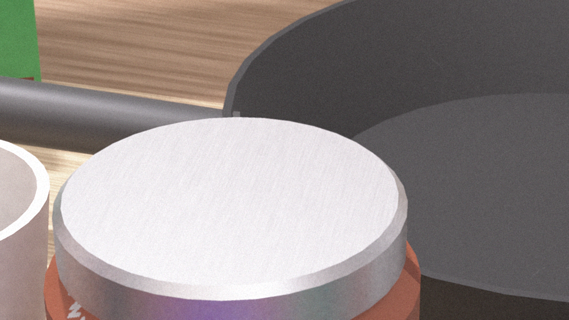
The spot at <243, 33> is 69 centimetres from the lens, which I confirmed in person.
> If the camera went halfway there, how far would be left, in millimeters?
345 mm.
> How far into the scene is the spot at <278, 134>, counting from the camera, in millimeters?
355 mm.
